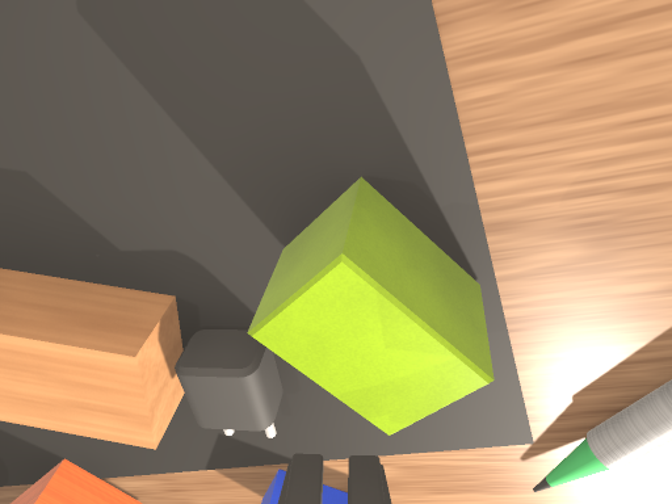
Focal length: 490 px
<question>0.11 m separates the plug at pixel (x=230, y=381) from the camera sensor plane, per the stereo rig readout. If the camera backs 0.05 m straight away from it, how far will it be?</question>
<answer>0.16 m</answer>
